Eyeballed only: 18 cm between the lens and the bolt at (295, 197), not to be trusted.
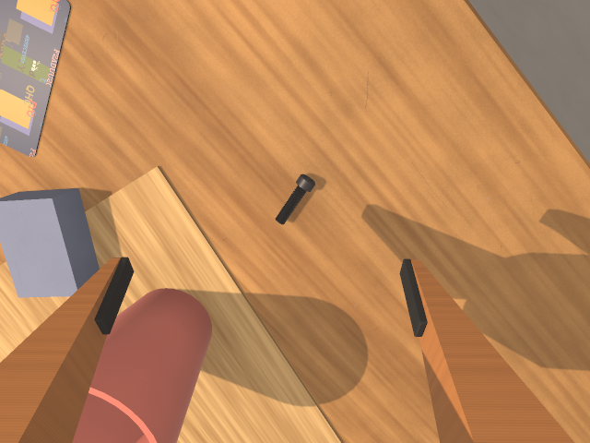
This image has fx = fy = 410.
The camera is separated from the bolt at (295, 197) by 21.2 cm.
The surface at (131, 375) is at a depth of 16.6 cm.
